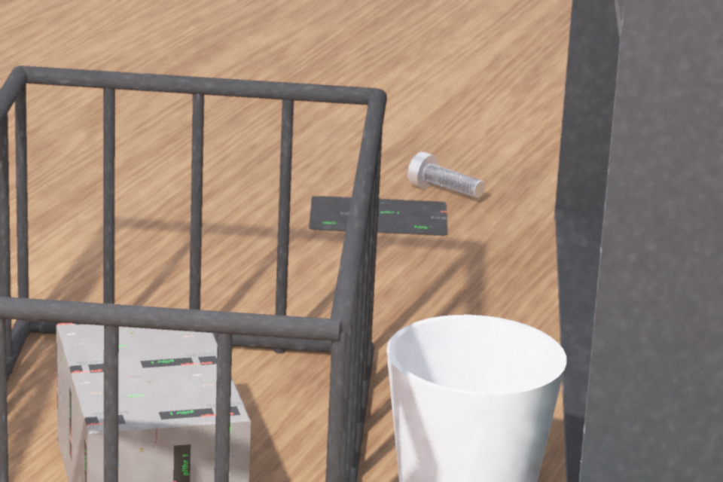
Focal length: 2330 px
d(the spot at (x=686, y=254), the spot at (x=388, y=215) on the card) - 484 mm.
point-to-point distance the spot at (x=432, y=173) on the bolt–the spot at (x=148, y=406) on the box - 464 mm.
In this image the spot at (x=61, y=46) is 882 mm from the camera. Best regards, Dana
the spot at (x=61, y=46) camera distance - 882 mm.
